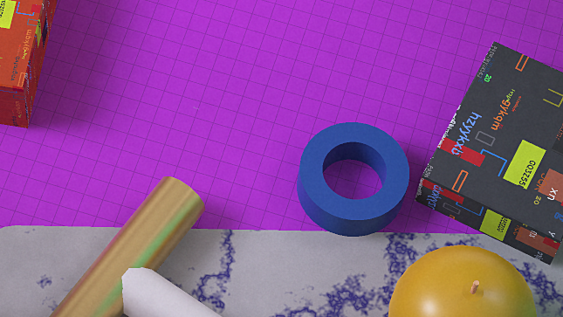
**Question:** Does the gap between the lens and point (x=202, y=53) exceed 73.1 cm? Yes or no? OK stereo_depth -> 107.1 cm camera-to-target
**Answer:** yes

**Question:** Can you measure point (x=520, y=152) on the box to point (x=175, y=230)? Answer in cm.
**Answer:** about 19 cm

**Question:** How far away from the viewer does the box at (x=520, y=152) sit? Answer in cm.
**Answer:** about 101.9 cm

